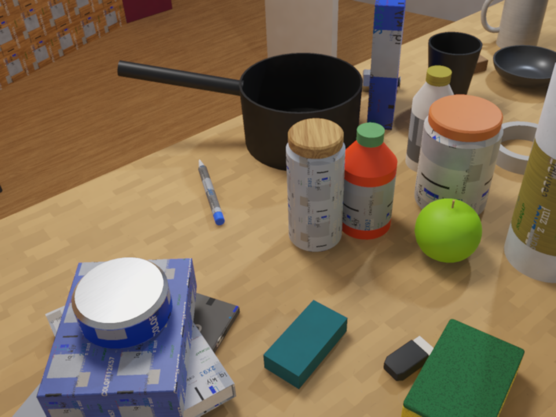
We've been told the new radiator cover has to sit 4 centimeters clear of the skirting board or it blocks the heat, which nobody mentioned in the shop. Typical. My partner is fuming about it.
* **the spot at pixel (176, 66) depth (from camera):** 308 centimeters
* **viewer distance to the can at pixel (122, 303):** 53 centimeters
